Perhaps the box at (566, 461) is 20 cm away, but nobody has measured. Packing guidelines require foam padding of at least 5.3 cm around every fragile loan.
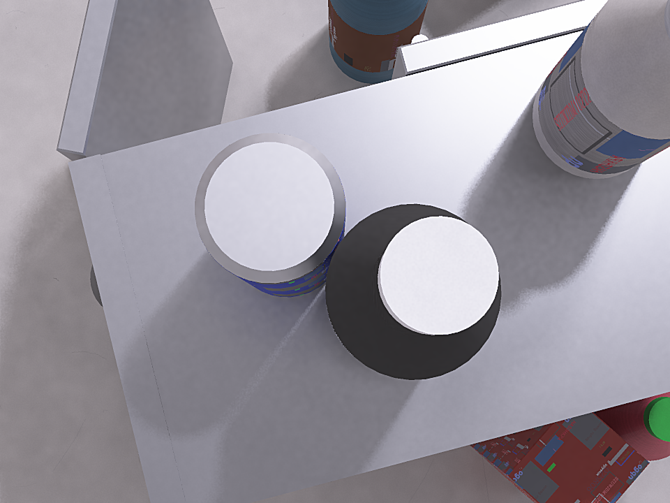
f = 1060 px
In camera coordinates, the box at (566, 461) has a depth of 68.6 cm.
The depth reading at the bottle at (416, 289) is 26.9 cm.
